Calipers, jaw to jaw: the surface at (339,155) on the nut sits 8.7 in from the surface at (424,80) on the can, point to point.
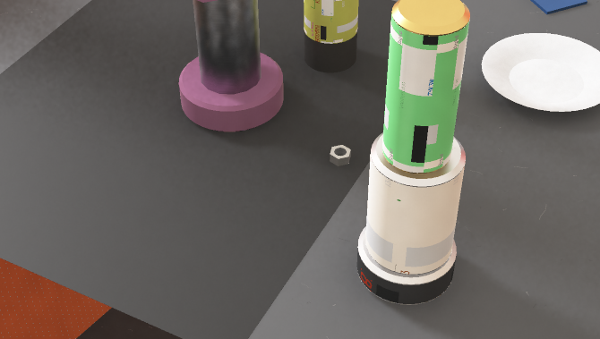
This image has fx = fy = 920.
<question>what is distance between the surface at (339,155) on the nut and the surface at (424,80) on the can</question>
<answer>8.7 in</answer>
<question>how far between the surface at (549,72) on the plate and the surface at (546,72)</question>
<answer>roughly 0.1 in</answer>
